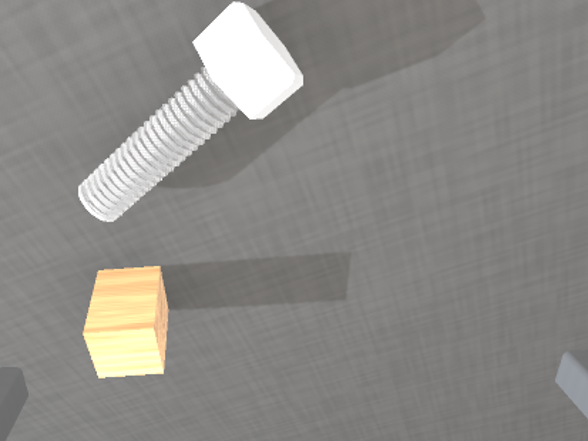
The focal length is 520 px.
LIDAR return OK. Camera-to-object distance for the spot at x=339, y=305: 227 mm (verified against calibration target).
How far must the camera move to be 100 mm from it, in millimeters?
127
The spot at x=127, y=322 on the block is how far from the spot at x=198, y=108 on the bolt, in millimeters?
80
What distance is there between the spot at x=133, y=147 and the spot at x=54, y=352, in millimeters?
122
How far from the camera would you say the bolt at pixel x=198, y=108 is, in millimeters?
147
